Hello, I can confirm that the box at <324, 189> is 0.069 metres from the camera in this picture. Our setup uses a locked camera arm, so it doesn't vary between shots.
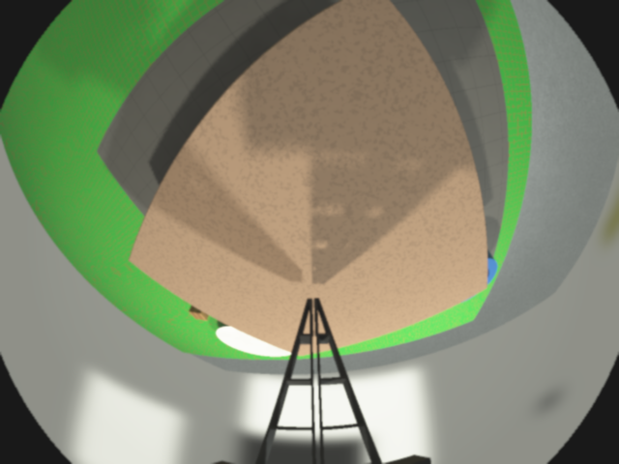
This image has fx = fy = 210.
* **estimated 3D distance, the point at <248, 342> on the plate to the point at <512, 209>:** 0.438 metres
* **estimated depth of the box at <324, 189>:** 0.069 metres
